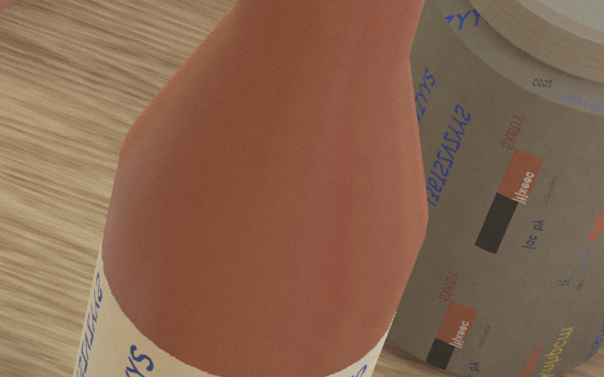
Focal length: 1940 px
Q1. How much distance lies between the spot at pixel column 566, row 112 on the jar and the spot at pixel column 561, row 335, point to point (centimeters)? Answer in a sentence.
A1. Taking depth into account, the spot at pixel column 566, row 112 on the jar and the spot at pixel column 561, row 335 are 8.4 cm apart.

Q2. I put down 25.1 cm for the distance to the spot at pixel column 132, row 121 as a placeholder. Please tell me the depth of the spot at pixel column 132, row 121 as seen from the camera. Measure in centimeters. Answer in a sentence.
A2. The range from the camera to the spot at pixel column 132, row 121 is 56.7 cm.

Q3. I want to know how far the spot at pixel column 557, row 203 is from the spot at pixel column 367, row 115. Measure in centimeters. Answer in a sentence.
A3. A string stretched from the spot at pixel column 557, row 203 to the spot at pixel column 367, row 115 would measure 14.5 cm.

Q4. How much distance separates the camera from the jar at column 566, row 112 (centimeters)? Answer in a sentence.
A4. The range from the camera to the jar at column 566, row 112 is 44.9 cm.

